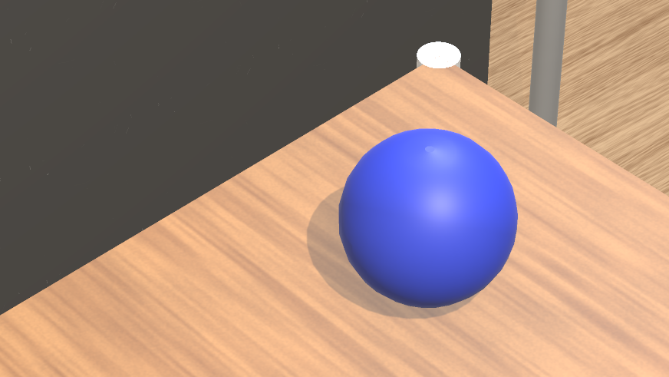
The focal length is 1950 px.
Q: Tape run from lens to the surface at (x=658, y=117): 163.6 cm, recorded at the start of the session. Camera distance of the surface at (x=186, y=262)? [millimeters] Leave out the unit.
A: 330
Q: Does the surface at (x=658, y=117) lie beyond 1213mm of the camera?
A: Yep.
